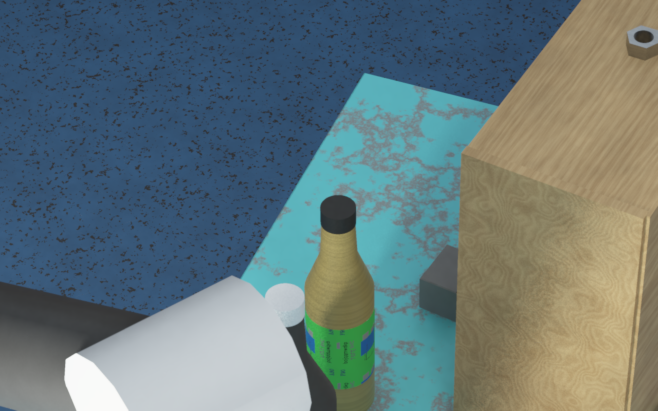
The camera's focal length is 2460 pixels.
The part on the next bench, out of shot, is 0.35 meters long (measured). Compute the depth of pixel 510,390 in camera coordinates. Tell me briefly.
Maybe 2.09 meters.
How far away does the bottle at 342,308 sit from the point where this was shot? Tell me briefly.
2.08 meters, roughly.
